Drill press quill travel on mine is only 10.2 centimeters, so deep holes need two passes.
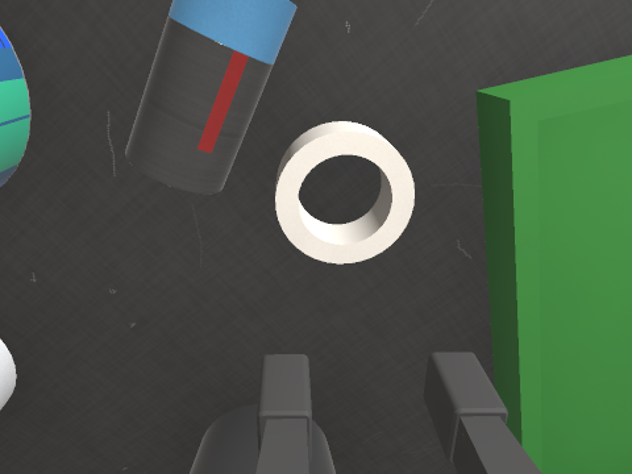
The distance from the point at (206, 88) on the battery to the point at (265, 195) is 5.5 centimeters.
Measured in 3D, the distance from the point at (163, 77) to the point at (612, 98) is 13.1 centimeters.
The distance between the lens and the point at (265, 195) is 17.4 centimeters.
